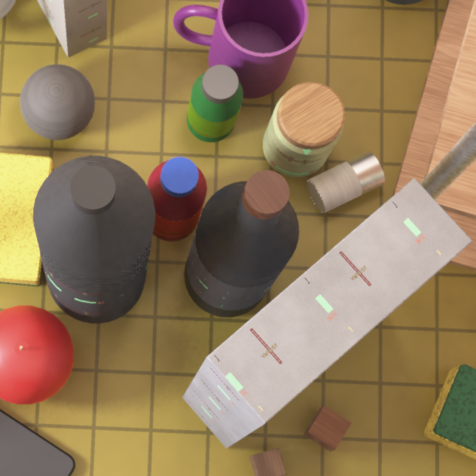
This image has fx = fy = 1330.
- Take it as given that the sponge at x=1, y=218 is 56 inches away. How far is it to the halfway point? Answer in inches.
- 28 inches.
